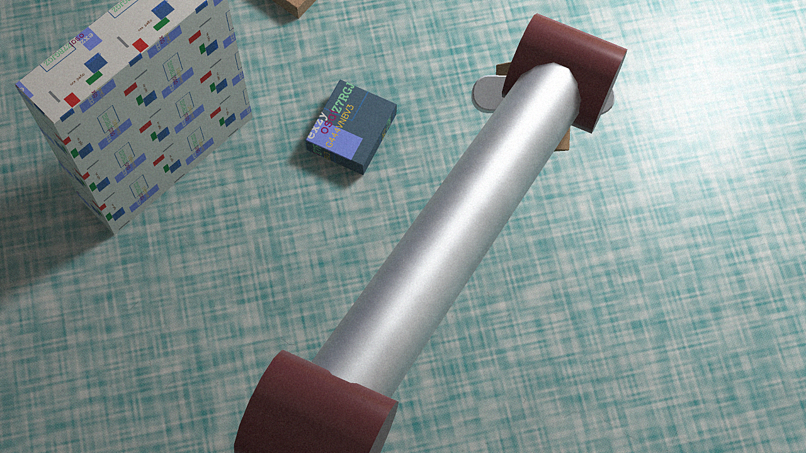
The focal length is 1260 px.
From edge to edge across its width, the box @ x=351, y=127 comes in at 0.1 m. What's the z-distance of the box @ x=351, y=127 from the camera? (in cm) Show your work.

True span ≈ 10.0 cm (from the question)
Opposite edges: (322, 110), (380, 142)
Span in pixels = √((380 - 322)² + (142 - 110)²) = 66 px
Distance from the camera = focal length · true span / span in pixels = 1260 · 10.0 / 66 = 190.9 cm
